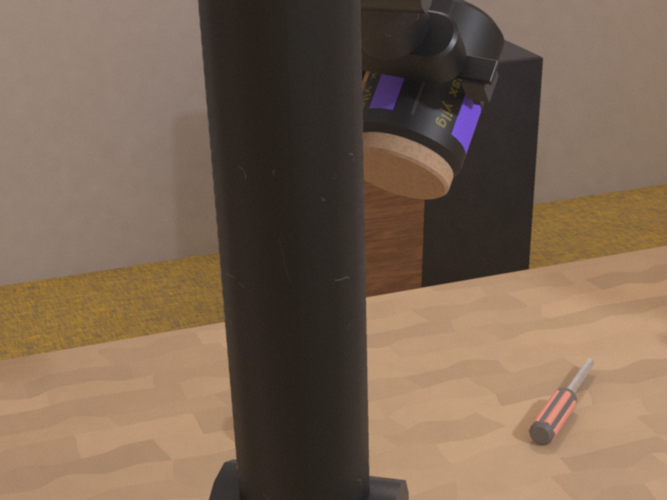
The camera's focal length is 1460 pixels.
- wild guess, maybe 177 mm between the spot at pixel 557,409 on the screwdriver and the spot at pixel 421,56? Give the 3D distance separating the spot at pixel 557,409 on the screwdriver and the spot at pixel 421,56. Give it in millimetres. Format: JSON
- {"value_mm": 432}
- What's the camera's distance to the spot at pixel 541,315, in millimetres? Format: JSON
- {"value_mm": 1527}
